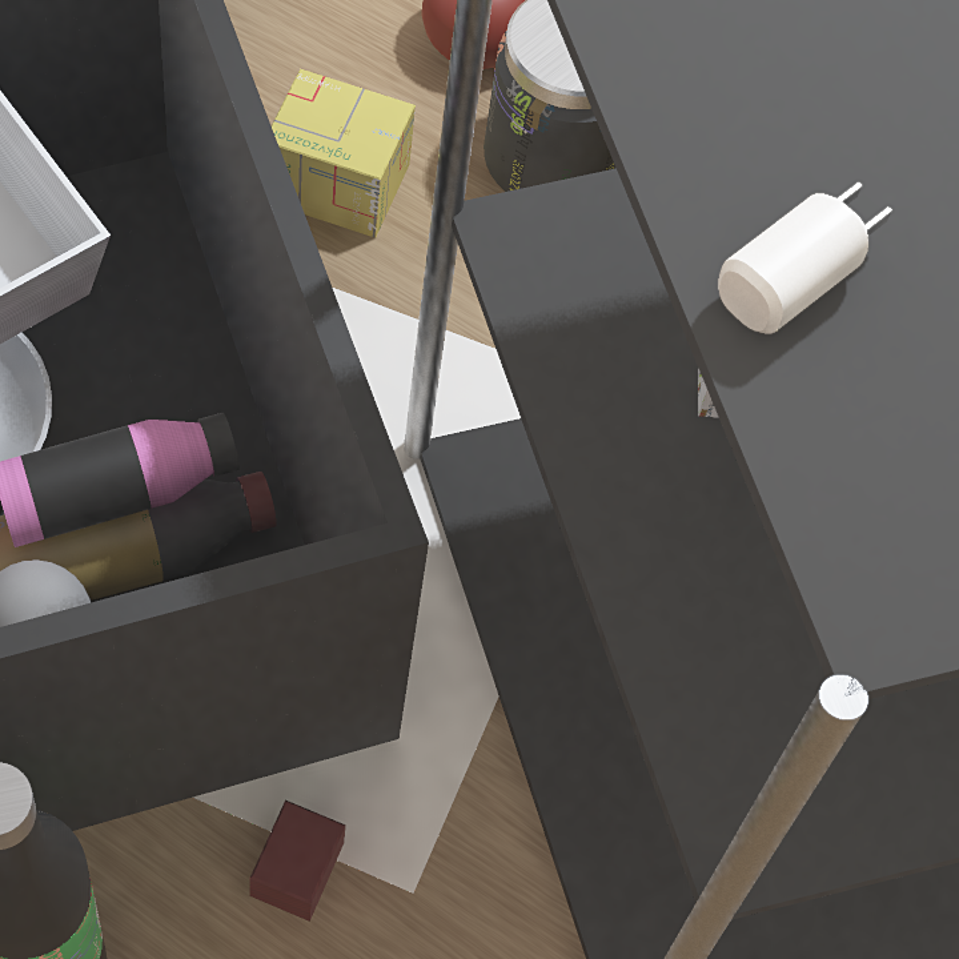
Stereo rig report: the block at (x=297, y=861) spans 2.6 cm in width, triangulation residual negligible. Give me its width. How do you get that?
Actual size = 2.6 cm, as given
No estimate is needed, so the answer is 2.6 cm.
